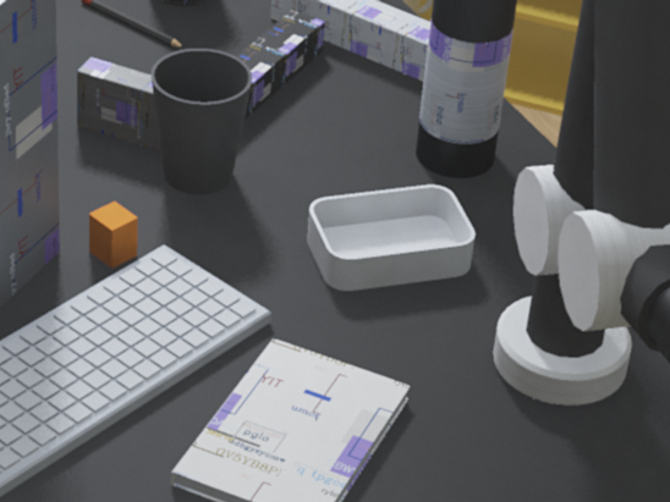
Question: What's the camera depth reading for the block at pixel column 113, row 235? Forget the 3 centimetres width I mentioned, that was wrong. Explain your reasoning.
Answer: Actual size ≈ 4.1 cm
Edge pixels: (89, 235), (136, 235)
Size in the image = 136 − 89 = 47 px
Focal length ≈ 2090 px
Depth = focal length × actual size ÷ size in the image = 2090 × 4.1 ÷ 47 = 182.3 cm
